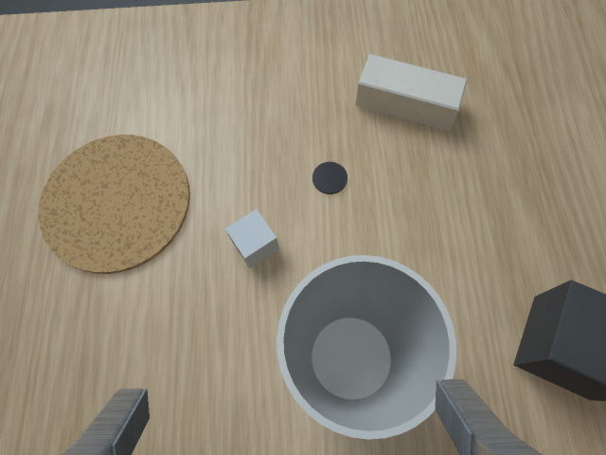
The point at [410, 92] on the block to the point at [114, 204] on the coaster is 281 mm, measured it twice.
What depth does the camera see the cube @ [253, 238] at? 365 mm.
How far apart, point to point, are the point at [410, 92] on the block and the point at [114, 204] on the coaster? 281 mm.
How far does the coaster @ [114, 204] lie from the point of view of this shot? 406 mm.
